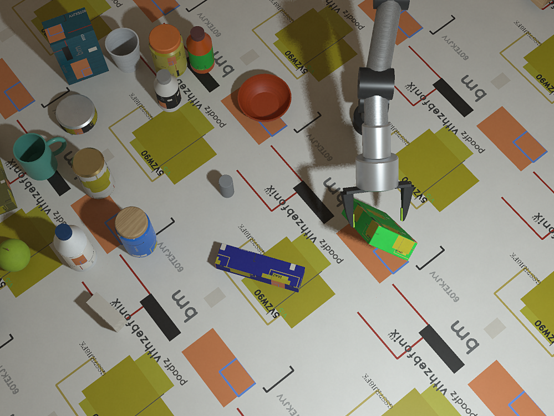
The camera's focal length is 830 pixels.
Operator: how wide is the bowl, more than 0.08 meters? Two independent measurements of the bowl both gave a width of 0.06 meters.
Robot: No
